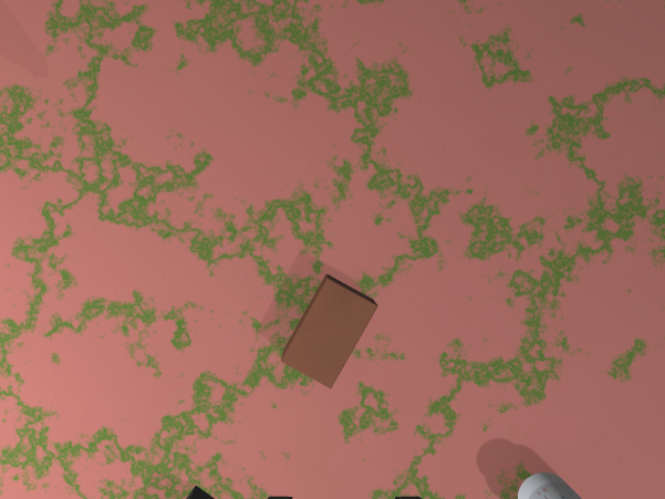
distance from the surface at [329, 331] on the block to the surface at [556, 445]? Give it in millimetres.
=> 209 mm
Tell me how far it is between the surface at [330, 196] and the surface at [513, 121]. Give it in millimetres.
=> 152 mm
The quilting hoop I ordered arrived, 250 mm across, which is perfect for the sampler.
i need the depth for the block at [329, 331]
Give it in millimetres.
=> 343 mm
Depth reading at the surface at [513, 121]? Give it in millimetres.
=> 372 mm
